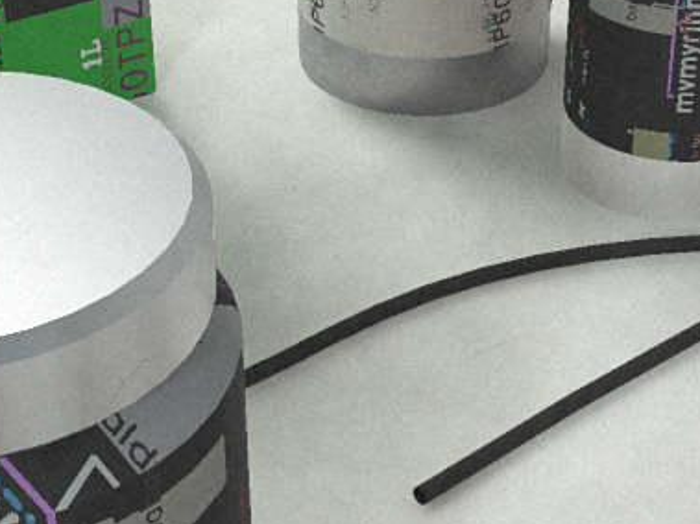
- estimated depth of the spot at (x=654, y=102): 16.1 inches
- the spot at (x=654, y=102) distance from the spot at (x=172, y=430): 8.4 inches
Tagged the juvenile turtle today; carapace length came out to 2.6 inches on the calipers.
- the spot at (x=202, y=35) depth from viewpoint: 19.4 inches
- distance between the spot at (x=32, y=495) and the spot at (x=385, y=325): 7.6 inches
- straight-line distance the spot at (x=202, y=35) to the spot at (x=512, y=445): 6.7 inches
